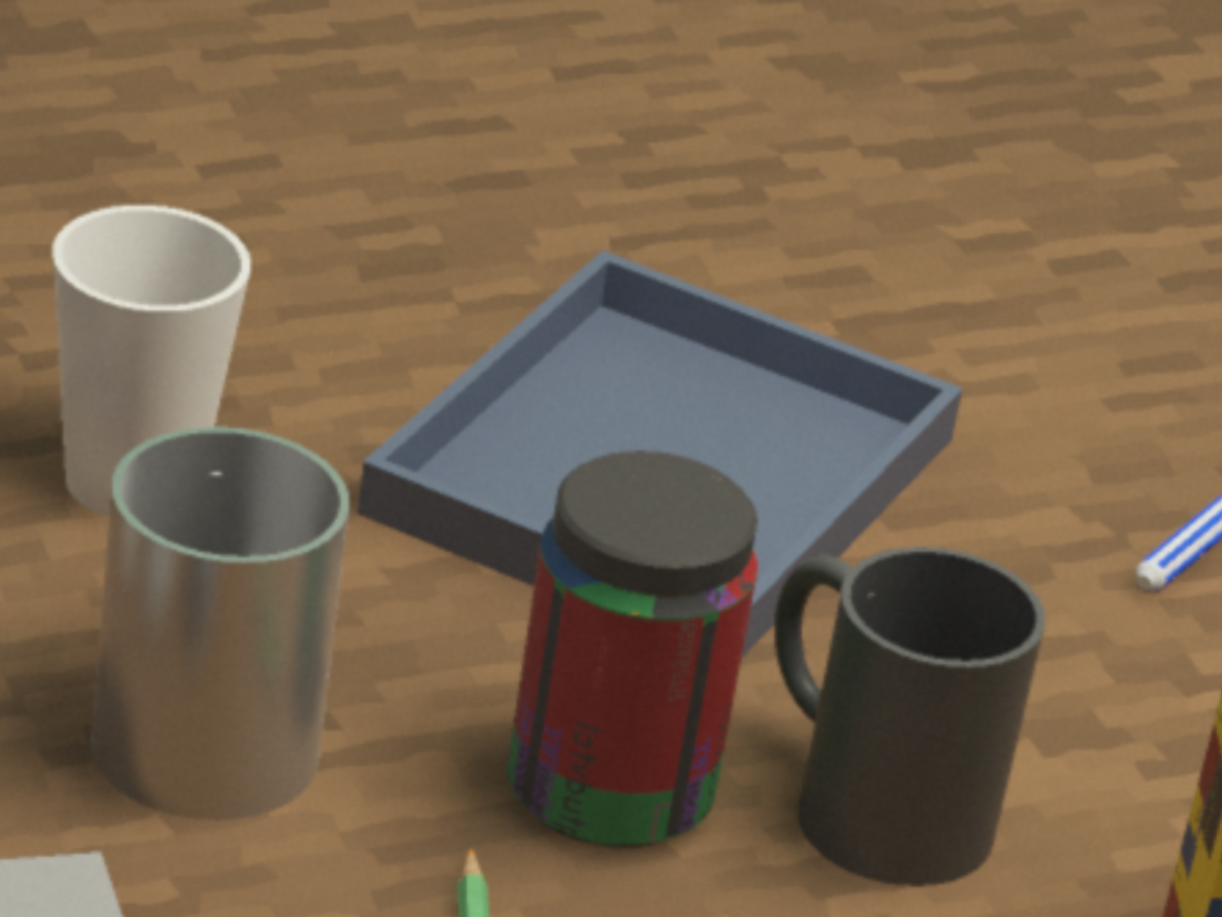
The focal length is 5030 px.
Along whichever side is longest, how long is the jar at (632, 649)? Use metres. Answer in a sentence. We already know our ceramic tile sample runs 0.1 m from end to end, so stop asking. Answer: It's 0.13 m long.
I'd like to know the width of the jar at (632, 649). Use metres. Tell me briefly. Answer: Approximately 0.07 m.
